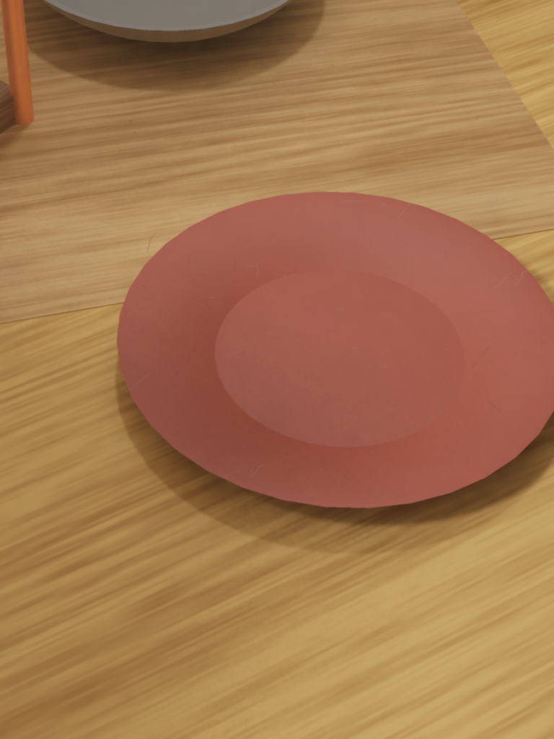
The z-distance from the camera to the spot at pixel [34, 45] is 78.1 cm.
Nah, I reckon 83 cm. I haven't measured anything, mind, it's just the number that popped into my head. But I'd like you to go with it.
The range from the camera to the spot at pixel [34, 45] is 78.1 cm.
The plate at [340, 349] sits 63.3 cm from the camera.
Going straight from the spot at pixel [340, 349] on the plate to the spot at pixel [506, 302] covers 7.2 cm.
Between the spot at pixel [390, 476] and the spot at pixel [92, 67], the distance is 29.7 cm.
